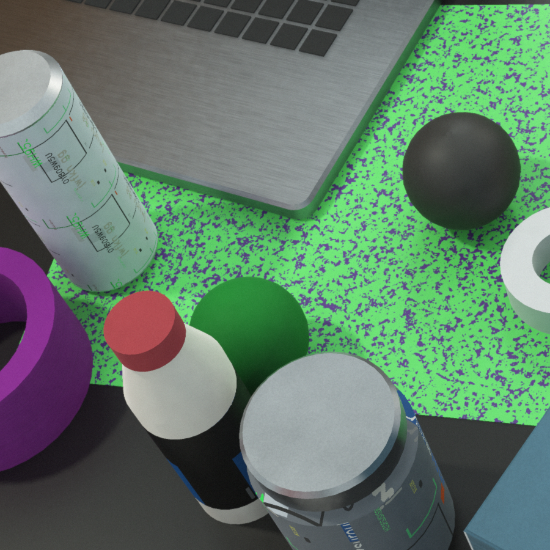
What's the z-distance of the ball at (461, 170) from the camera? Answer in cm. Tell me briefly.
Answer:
Depth: 71.6 cm.
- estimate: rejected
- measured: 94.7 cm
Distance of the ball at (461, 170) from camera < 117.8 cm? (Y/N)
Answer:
Y
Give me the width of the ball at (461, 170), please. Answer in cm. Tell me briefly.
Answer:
7.3 cm wide.
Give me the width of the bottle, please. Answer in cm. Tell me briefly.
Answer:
5.9 cm
